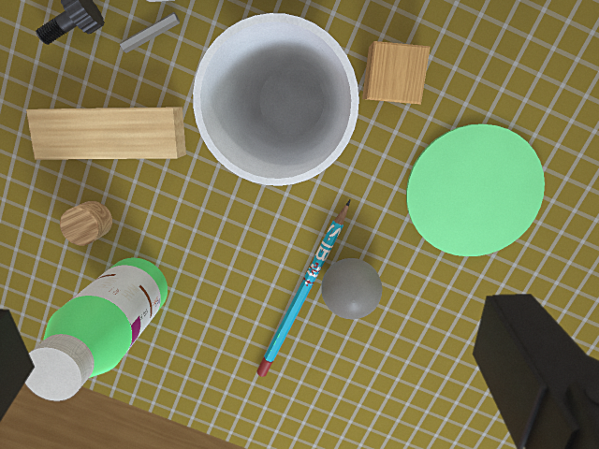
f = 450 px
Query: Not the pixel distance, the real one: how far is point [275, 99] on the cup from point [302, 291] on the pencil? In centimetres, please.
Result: approximately 12.9 centimetres
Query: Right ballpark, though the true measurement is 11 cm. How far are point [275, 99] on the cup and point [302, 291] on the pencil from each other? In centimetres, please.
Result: 11 centimetres
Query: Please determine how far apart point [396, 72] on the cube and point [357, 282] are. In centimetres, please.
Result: approximately 10.6 centimetres
